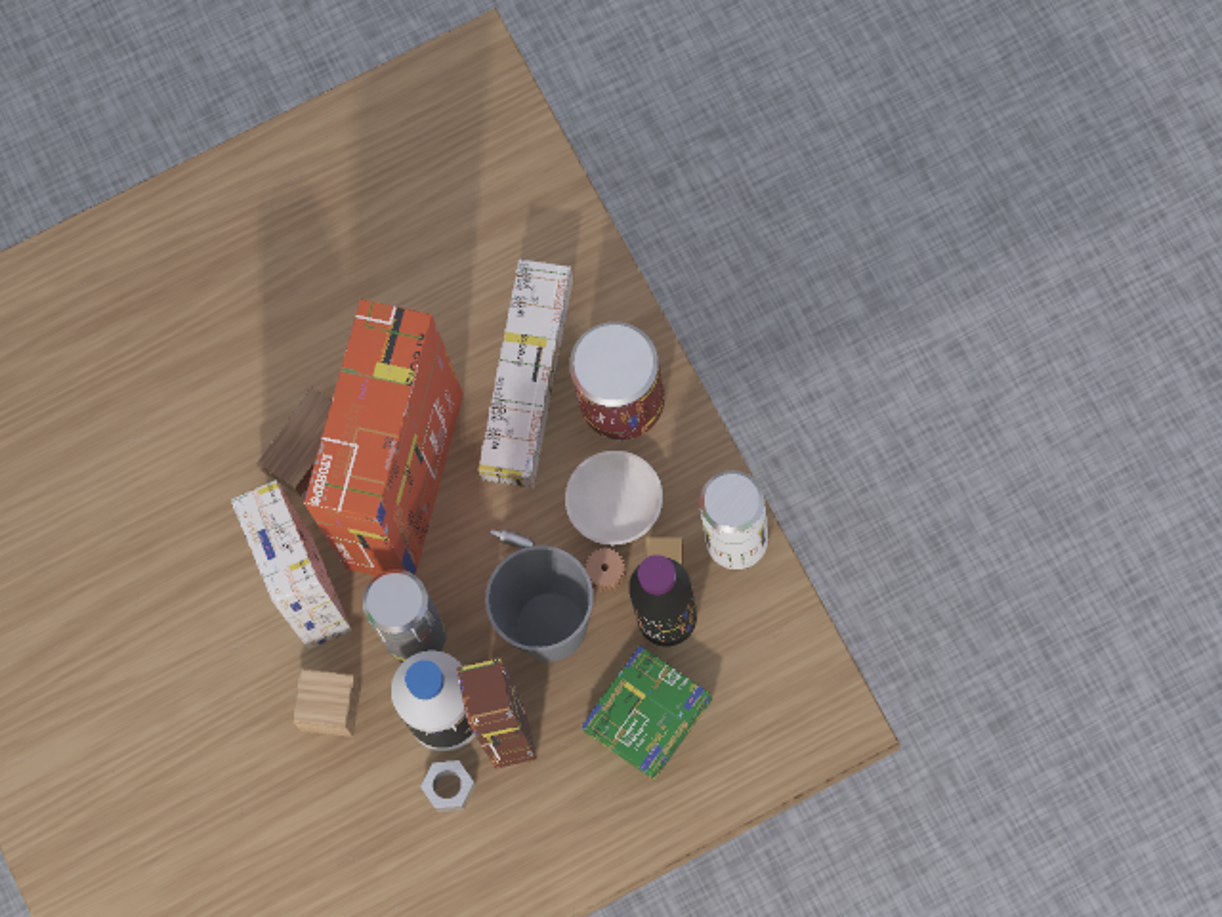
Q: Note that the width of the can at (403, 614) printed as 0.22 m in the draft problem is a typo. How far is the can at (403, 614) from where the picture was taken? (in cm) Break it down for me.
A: Physical span ~ 4.9 cm
Edge pixels: (376, 630), (430, 601)
Apparent span = sqrt((430 - 376)**2 + (630 - 601)**2) = 61 px
Focal length ~ 3200 px
Distance from the camera = focal length * physical span / apparent span = 3200 * 4.9 / 61 = 257.0 cm
